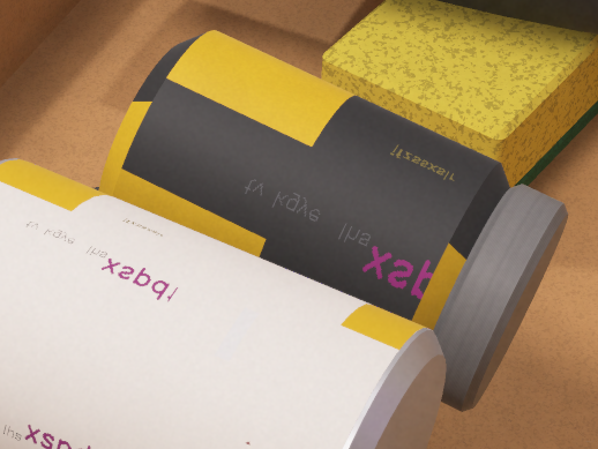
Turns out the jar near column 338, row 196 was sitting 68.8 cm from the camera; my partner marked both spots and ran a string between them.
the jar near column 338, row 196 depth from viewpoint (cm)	68.8
